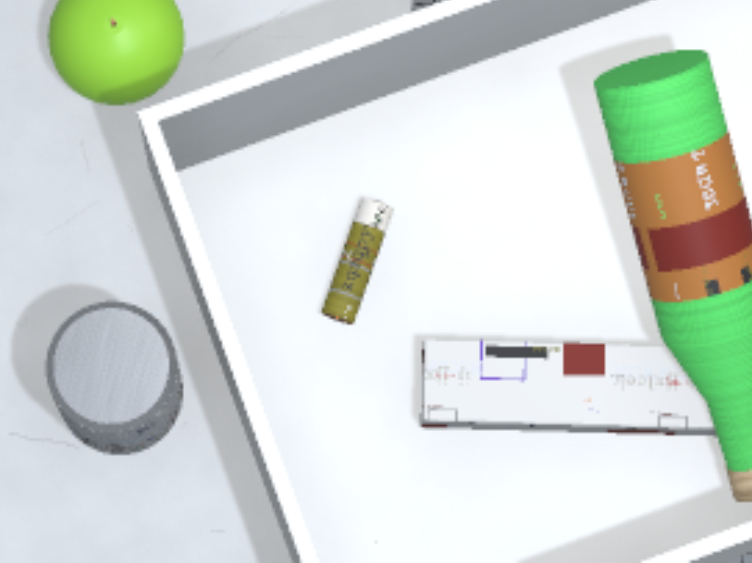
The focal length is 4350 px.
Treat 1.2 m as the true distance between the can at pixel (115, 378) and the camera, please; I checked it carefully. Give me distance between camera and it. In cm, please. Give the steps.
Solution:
Depth: about 120.0 cm, as given
So the depth is 120.0 cm.
